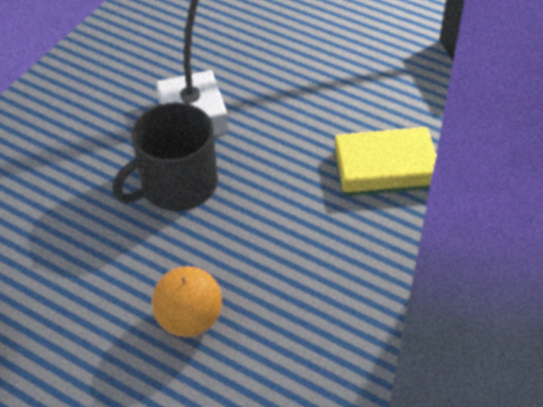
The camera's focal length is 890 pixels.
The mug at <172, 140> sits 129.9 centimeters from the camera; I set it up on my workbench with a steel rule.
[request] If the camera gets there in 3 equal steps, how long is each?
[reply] 43.3 centimeters
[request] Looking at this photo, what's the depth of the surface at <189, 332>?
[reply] 109.1 centimeters
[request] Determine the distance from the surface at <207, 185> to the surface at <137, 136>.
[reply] 11.8 centimeters
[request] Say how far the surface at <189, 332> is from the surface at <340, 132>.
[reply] 42.2 centimeters
